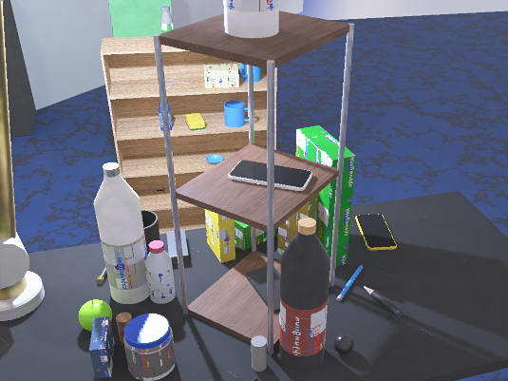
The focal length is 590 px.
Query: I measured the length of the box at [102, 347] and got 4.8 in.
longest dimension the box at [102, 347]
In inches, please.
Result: 4.8 in
